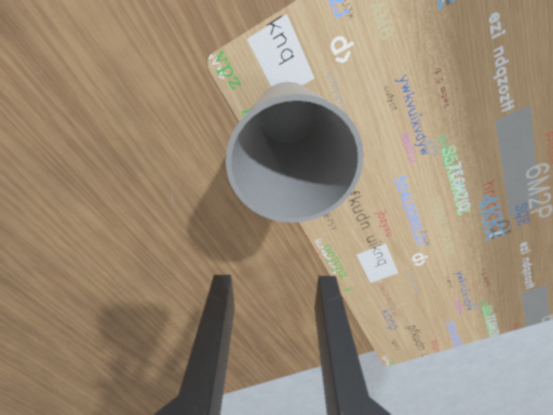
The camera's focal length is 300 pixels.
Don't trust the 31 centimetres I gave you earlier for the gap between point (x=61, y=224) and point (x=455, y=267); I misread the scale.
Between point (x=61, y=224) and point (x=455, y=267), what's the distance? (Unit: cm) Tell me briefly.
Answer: roughly 43.2 centimetres
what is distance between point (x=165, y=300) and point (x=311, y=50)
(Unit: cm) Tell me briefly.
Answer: approx 32 centimetres
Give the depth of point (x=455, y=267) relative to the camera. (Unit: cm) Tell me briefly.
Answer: Somewhere near 34.8 centimetres.
